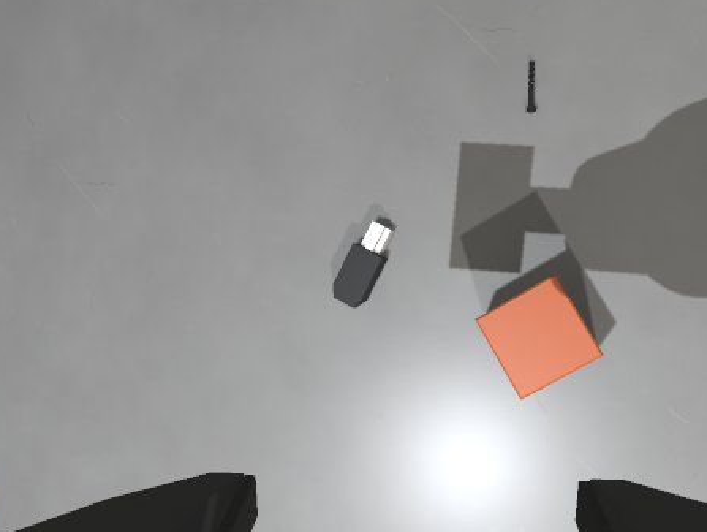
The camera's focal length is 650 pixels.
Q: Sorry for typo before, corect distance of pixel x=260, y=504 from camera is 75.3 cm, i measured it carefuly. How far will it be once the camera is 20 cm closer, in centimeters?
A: That would be 55.3 cm.
